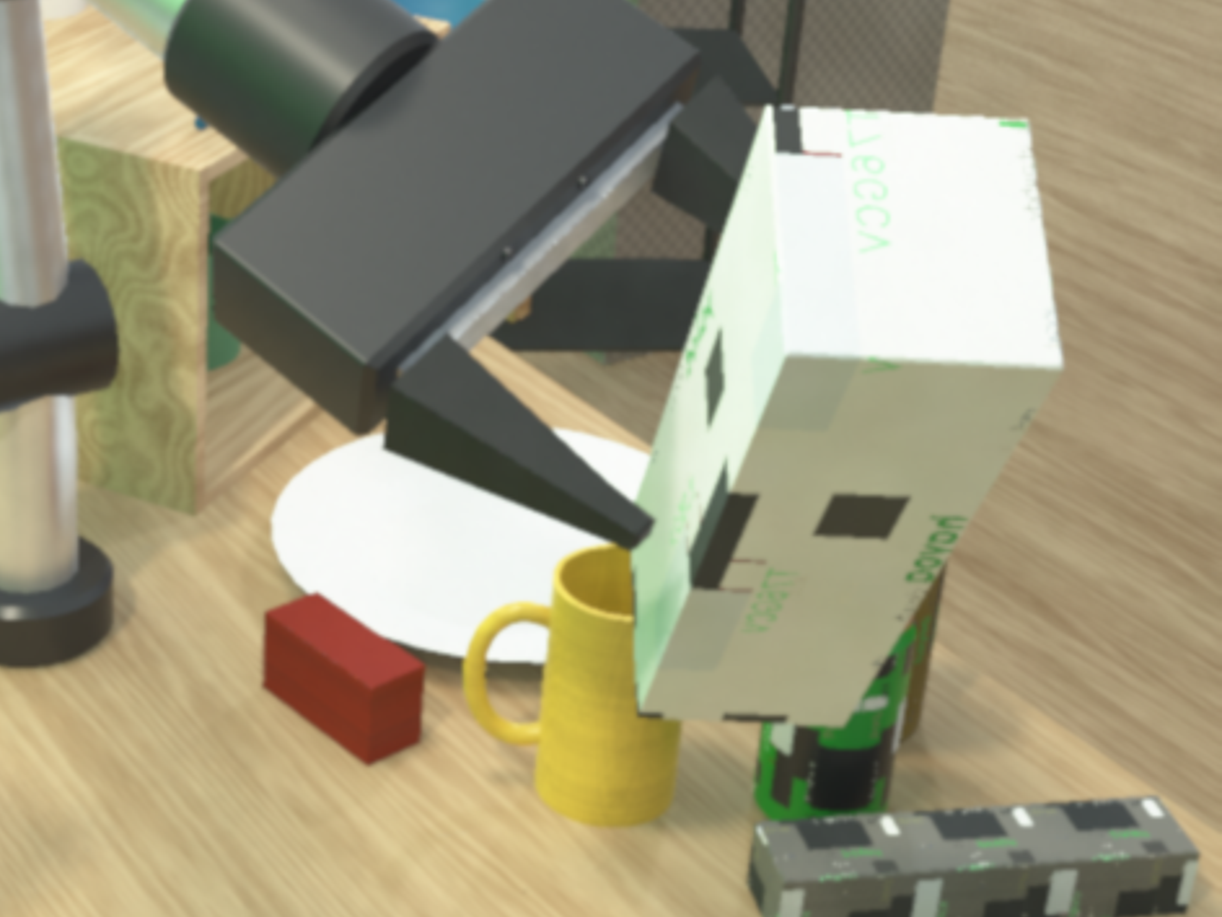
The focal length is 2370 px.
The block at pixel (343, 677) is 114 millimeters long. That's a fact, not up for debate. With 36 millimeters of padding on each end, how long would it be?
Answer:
186 millimeters
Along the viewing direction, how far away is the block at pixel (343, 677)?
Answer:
about 1361 millimeters
